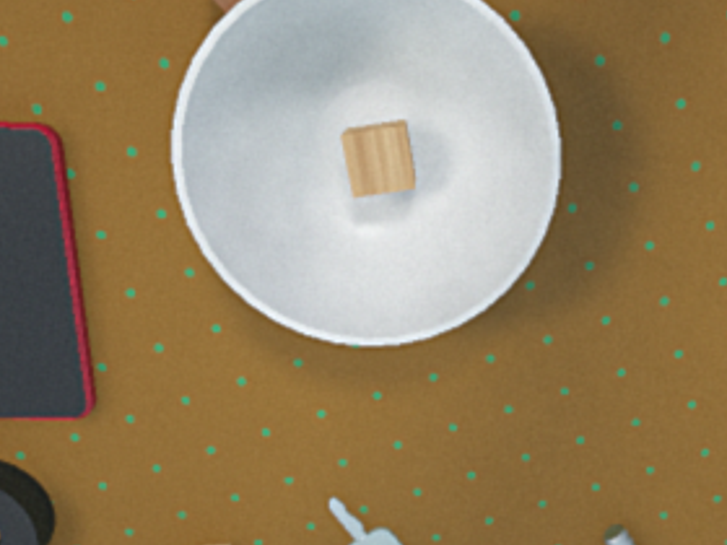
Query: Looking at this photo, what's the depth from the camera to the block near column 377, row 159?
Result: ~30 centimeters
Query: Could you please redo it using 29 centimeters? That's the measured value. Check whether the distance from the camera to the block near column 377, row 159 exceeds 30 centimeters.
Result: no
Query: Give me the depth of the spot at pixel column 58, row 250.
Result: ~34 centimeters
